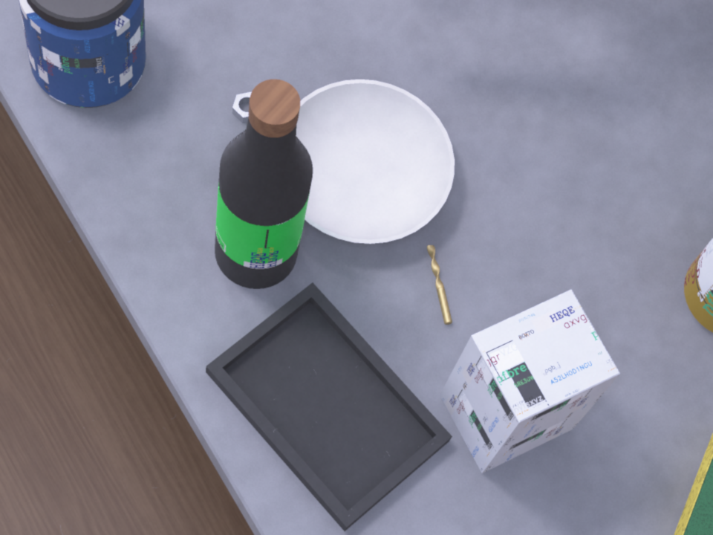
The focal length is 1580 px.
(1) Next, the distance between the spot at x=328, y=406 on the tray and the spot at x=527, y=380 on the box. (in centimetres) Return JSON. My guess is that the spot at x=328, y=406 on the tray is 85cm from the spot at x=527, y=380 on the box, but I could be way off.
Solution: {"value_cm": 17.1}
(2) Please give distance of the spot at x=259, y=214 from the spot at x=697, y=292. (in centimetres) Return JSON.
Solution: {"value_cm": 33.5}
